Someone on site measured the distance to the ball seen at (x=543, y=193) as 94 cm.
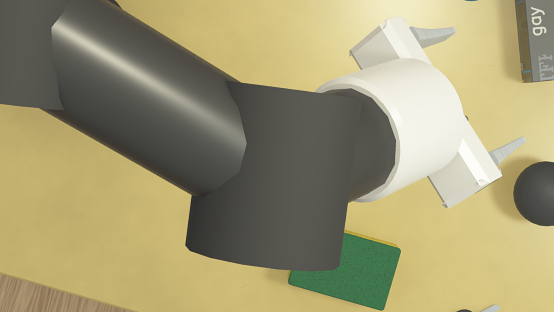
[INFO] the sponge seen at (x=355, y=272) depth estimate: 97 cm
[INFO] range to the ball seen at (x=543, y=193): 94 cm
